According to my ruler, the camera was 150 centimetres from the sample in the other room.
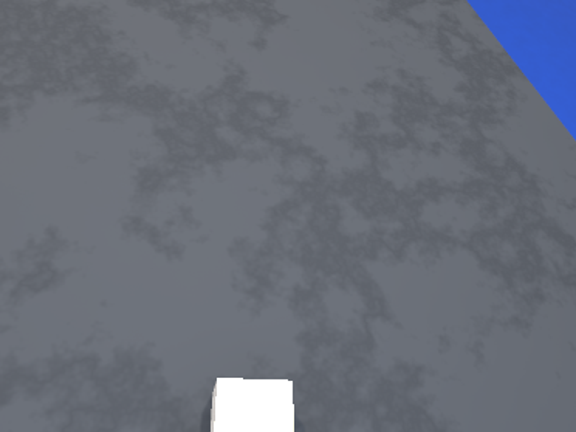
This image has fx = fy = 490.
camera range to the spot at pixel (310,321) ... 26.5 centimetres
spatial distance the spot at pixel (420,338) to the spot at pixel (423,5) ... 32.3 centimetres
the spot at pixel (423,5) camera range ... 45.7 centimetres
